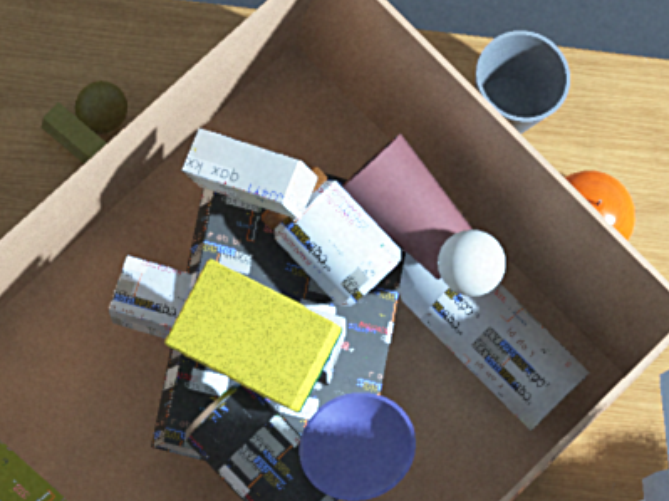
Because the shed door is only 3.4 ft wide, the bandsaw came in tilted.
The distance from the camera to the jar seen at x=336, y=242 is 8.8 ft.
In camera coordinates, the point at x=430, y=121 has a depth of 9.1 ft.
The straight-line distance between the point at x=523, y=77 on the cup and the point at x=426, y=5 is 2.2 ft.
